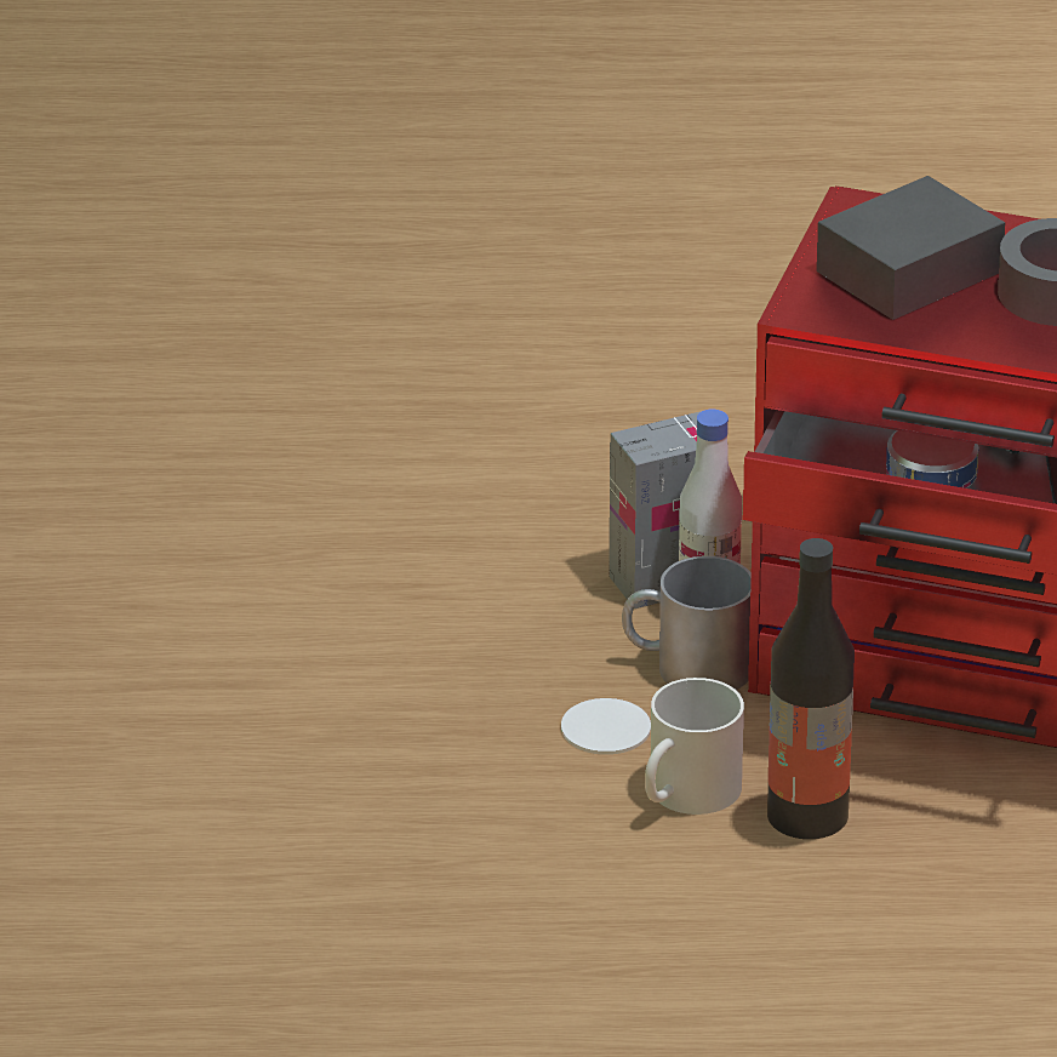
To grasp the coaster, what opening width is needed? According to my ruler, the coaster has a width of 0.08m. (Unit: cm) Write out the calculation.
Actual size ≈ 8.0 cm (your figure)
Answer: 8.0 cm
